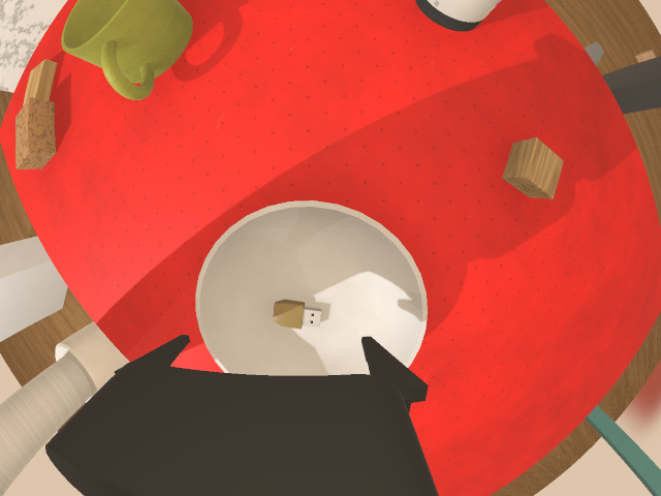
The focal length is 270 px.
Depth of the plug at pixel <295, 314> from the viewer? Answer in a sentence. The plug at pixel <295, 314> sits 6.8 in from the camera.
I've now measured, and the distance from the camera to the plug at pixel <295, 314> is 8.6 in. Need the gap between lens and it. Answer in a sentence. The z-distance from the camera to the plug at pixel <295, 314> is 8.6 in.
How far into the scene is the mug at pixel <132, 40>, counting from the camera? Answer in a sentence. The mug at pixel <132, 40> sits 5 in from the camera.
